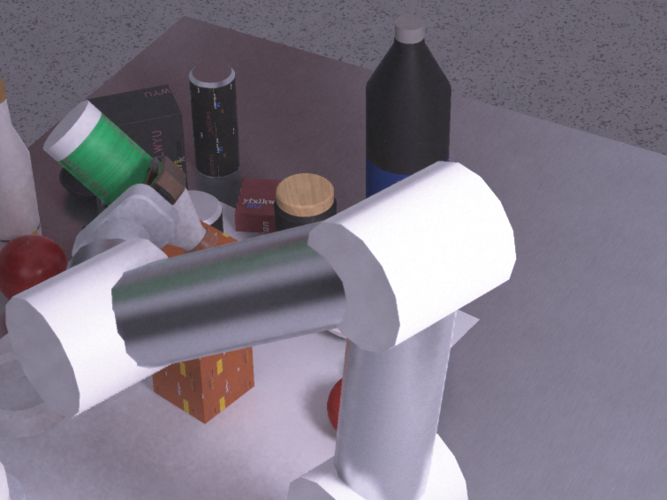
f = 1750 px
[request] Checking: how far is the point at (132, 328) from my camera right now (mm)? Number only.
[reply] 1278
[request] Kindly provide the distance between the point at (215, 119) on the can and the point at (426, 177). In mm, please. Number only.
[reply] 816
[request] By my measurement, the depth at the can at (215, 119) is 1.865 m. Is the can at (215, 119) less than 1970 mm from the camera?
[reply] Yes
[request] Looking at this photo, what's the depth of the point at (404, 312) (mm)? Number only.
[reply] 1090
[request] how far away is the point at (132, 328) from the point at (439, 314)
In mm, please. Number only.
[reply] 215
